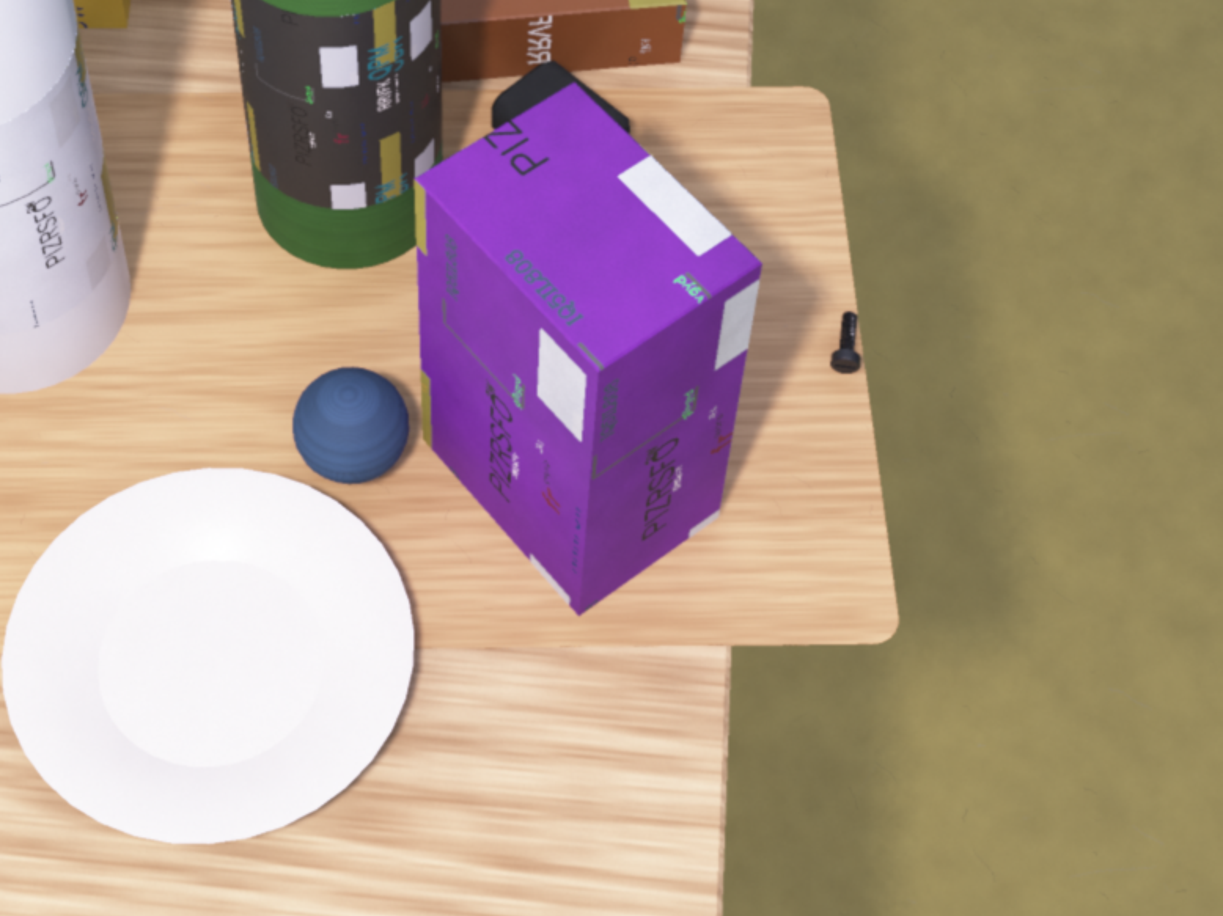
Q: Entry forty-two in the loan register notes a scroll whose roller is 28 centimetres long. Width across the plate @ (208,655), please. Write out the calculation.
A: Distance: about 80.4 cm
Opposite edges: (3, 655), (412, 655)
Size in the image = 412 - 3 = 409 px
Focal length: about 2330 px
Real size = distance * size in the image / focal length = 80.4 * 409 / 2330 = 14.1 cm
